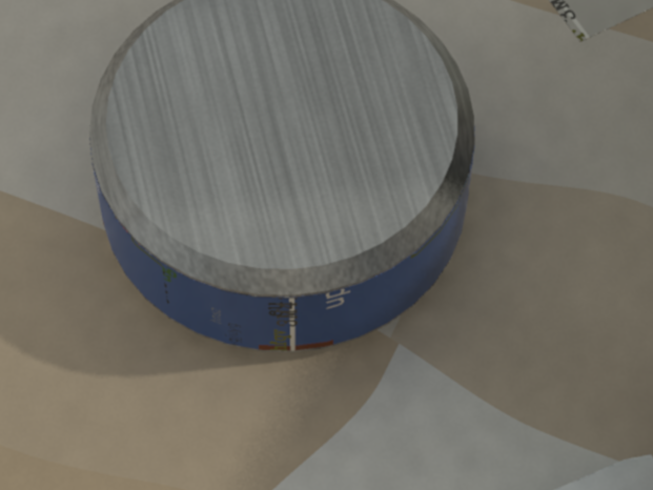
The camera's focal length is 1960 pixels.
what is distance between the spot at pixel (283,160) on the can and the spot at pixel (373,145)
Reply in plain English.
Straight-line distance, the spot at pixel (283,160) on the can to the spot at pixel (373,145): 0.02 meters.
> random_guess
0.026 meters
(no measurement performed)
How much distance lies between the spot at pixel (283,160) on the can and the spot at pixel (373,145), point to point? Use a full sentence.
In the real scene, the spot at pixel (283,160) on the can and the spot at pixel (373,145) are separated by 0.02 meters, point to point.
